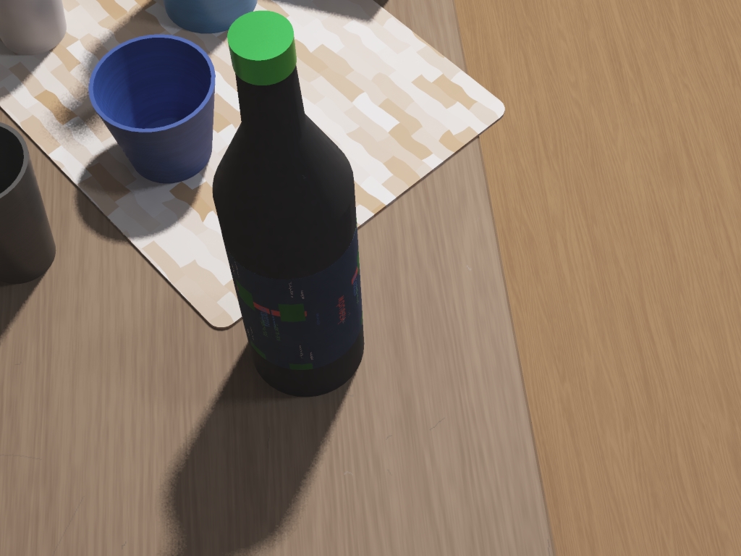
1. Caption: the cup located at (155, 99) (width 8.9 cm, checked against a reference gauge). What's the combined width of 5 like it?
44.5 cm
